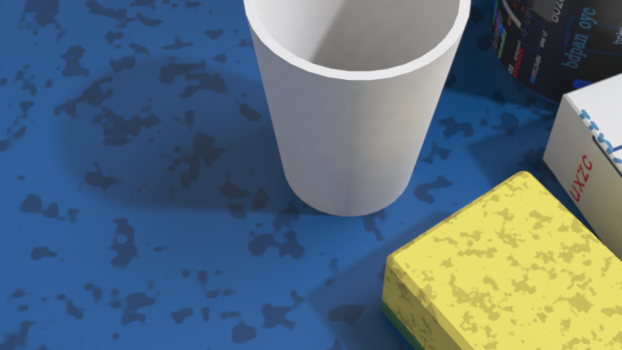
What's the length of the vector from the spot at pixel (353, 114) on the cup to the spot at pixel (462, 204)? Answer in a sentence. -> Measured point to point, the spot at pixel (353, 114) on the cup and the spot at pixel (462, 204) are 77 millimeters apart.
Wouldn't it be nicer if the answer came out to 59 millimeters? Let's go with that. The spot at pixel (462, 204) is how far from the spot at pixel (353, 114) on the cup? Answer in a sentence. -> The spot at pixel (353, 114) on the cup and the spot at pixel (462, 204) are 77 millimeters apart.
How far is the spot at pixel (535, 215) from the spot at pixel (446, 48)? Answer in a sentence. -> The straight-line distance between the spot at pixel (535, 215) and the spot at pixel (446, 48) is 63 millimeters.
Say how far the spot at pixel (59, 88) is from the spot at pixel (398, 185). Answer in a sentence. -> Taking depth into account, the spot at pixel (59, 88) and the spot at pixel (398, 185) are 134 millimeters apart.
